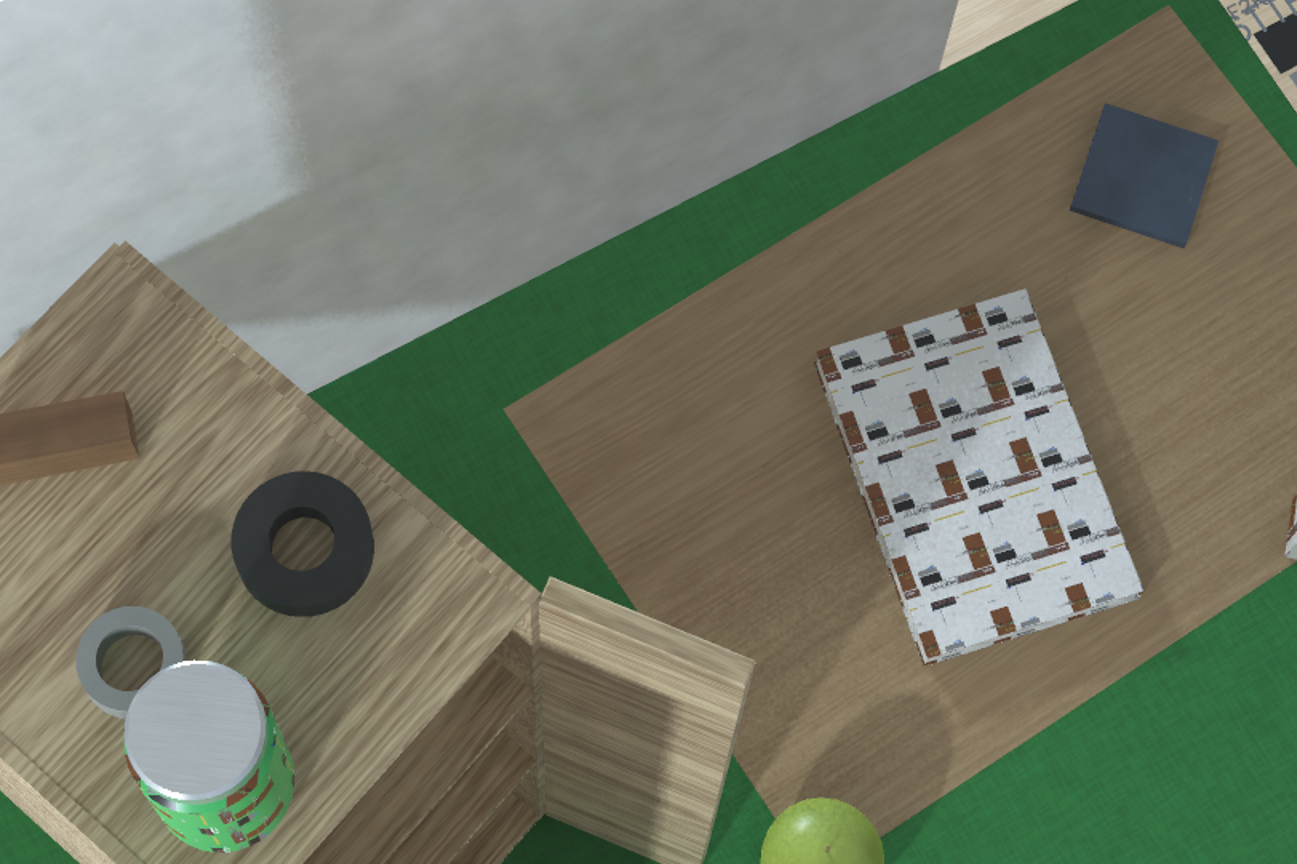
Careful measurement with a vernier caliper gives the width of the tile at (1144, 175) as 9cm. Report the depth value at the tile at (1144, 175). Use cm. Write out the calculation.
Real size ≈ 9.0 cm (as stated)
Edges: (1088, 157), (1202, 195)
Size in pixels = √((1202 - 1088)² + (195 - 157)²) = 120 px
Focal length ≈ 2970 px
Distance from the camera = focal length × real size / size in pixels = 2970 × 9.0 / 120 = 222.8 cm
